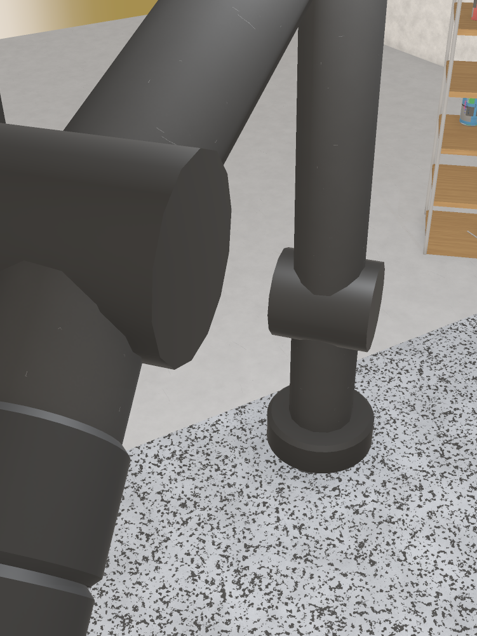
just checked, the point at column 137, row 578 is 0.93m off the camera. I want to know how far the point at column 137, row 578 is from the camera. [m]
0.93m
